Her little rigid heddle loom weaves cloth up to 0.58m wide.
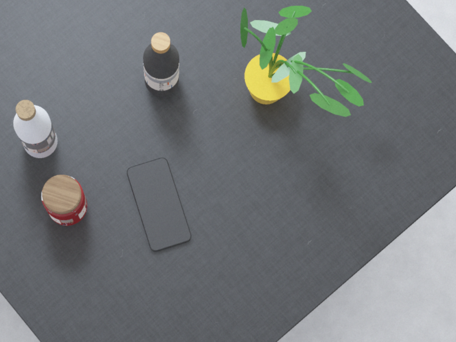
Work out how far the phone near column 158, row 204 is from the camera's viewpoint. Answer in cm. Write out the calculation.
True size ≈ 15.2 cm
Opposite edges: (145, 162), (172, 246)
Apparent size = √((172 - 145)² + (246 - 162)²) = 88 px
Focal length ≈ 1250 px
Distance from the camera = focal length · true size / apparent size = 1250 · 15.2 / 88 = 215.9 cm
